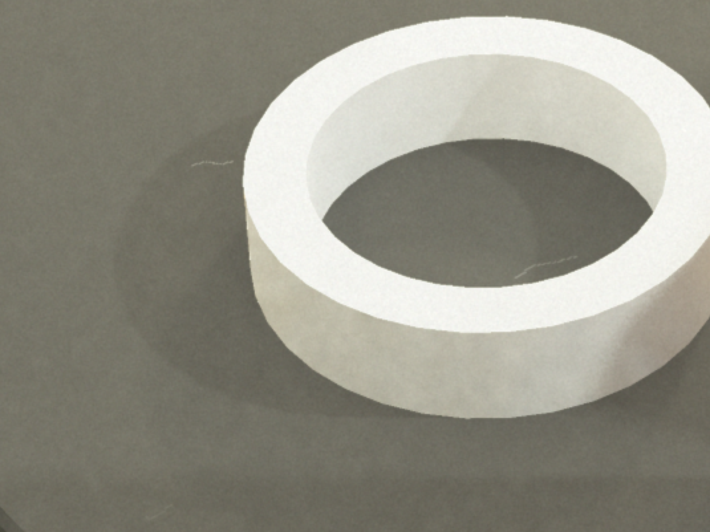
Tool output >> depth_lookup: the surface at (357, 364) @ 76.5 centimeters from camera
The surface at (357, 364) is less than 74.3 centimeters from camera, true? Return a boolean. False
